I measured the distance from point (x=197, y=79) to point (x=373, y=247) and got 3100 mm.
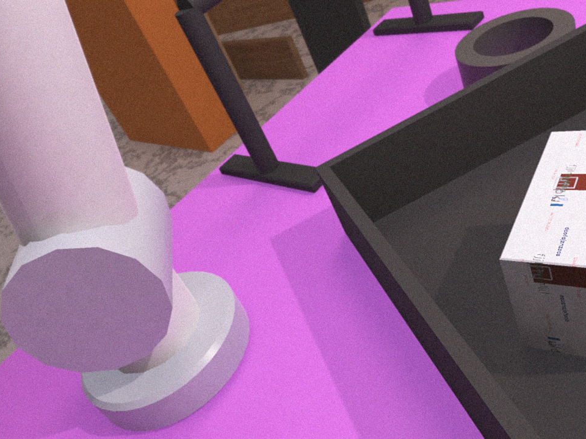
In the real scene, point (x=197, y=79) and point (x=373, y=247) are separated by 3100 mm, point to point.
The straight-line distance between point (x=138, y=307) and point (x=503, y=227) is 332 mm.
